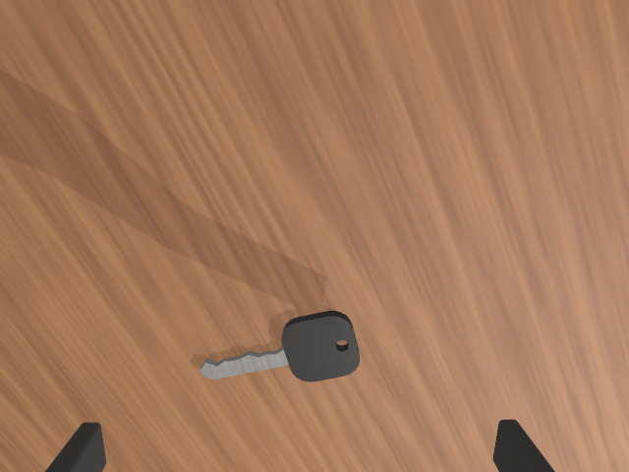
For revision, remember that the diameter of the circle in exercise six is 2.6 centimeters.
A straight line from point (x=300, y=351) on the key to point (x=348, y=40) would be 8.8 centimeters long.
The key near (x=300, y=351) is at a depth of 13.6 centimeters.
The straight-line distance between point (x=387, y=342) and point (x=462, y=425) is 4.1 centimeters.
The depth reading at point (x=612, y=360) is 13.8 centimeters.
